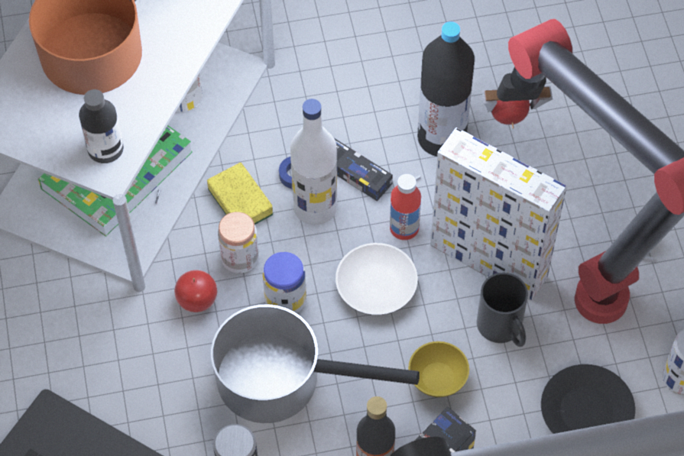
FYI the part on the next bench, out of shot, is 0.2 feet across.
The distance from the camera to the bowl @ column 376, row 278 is 9.3 feet.
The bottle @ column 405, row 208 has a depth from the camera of 9.2 feet.
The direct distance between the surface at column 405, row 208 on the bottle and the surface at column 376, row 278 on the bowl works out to 0.4 feet.
